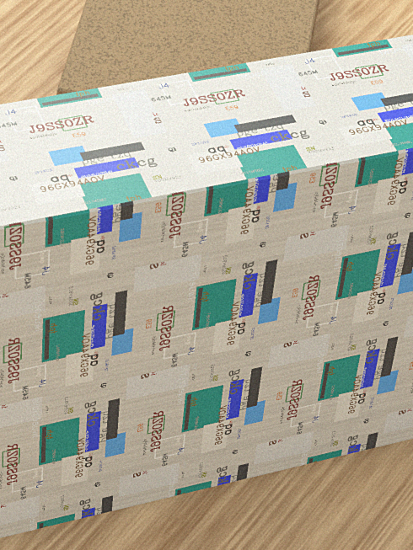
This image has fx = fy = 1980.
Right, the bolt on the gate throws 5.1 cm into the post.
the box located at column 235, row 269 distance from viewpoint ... 65.6 cm
